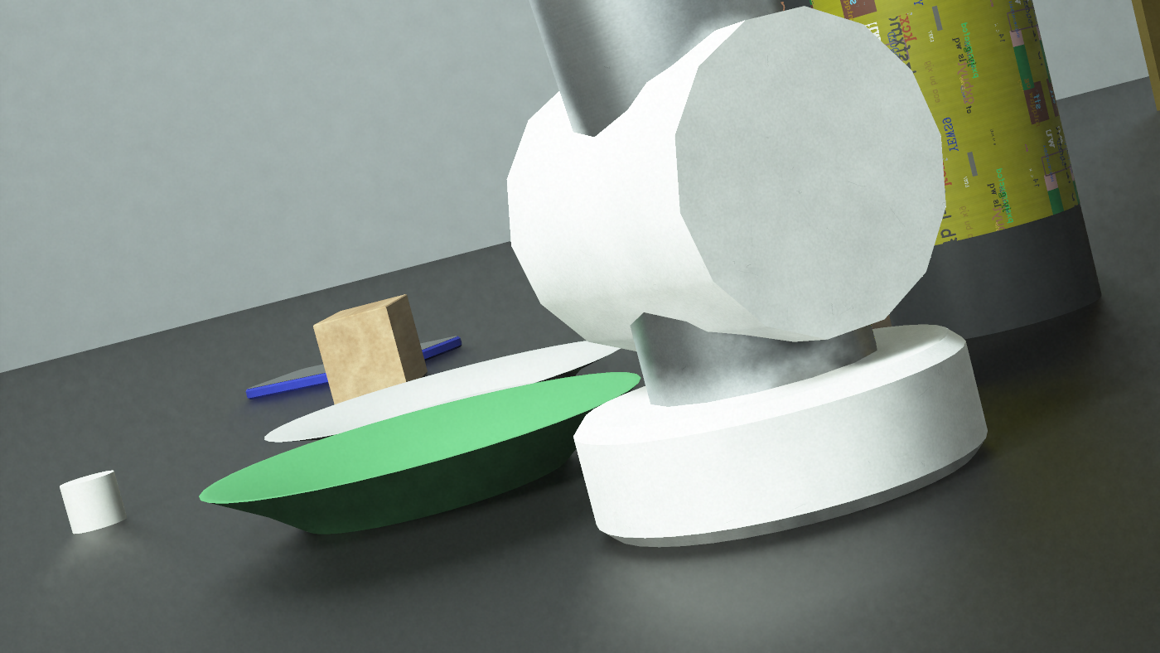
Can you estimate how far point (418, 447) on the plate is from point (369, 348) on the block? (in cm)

36.8 cm or so.

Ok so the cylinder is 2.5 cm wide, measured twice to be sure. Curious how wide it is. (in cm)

The stated value is 2.5 cm.

